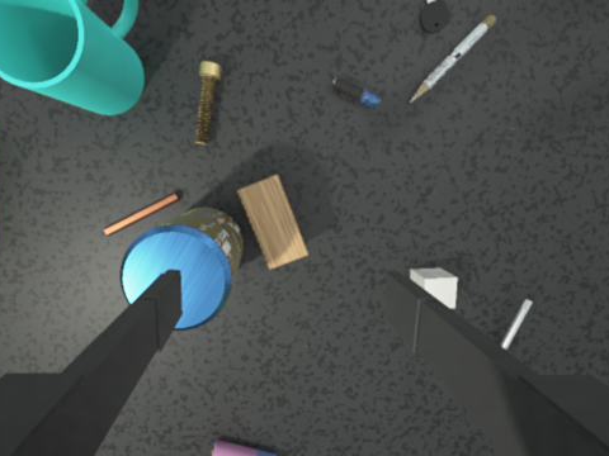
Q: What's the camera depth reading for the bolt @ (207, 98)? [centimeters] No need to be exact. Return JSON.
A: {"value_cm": 27}
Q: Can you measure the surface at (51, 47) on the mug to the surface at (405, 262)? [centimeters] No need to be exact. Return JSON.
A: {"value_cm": 37}
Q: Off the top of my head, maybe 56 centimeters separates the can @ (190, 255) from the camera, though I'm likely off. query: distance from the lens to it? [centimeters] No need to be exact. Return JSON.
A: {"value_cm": 20}
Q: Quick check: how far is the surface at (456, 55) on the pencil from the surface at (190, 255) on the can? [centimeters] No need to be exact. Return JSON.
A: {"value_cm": 28}
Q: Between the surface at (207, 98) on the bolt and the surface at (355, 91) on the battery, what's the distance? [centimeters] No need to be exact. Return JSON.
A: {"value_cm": 13}
